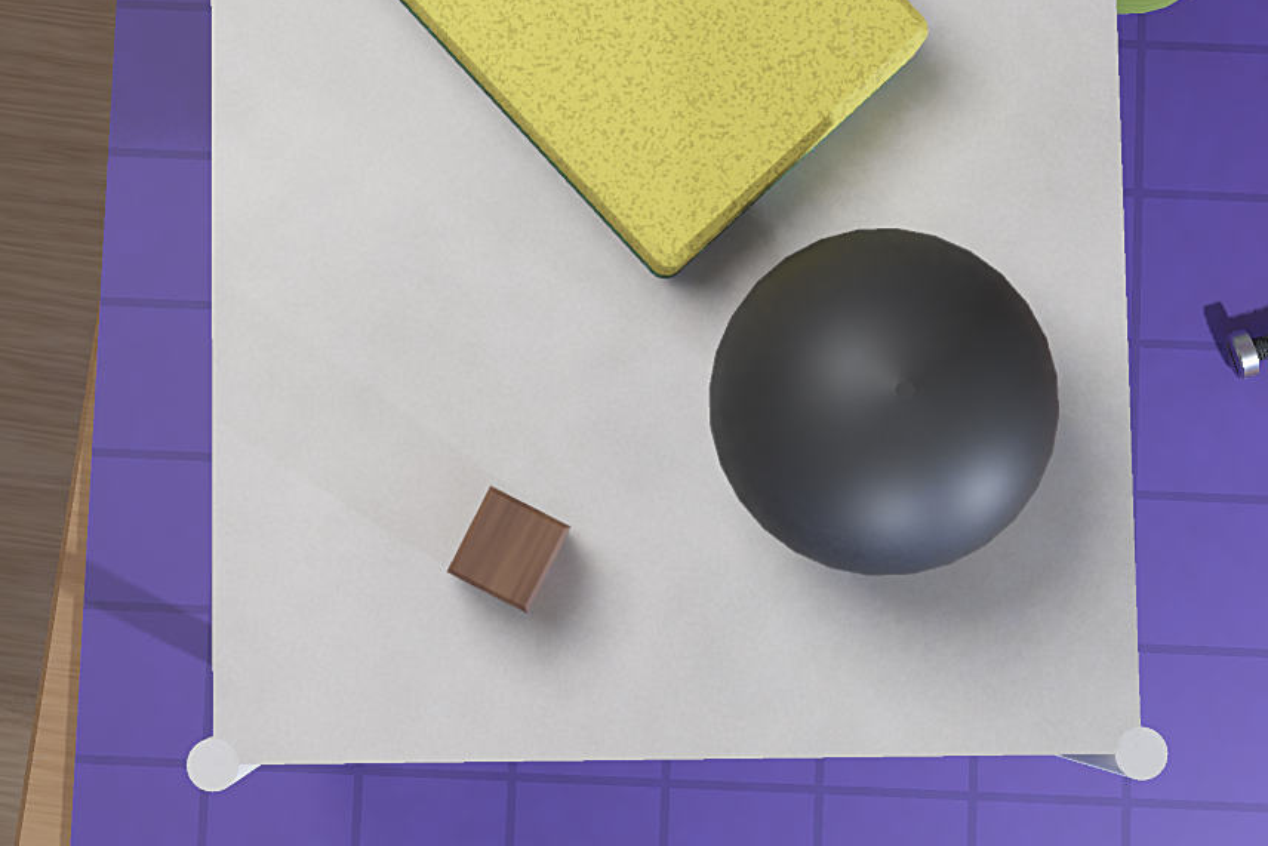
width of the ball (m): 0.065
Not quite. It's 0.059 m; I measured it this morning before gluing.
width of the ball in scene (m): 0.059
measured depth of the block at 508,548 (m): 0.538
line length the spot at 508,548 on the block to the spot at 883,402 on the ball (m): 0.076
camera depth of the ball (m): 0.504
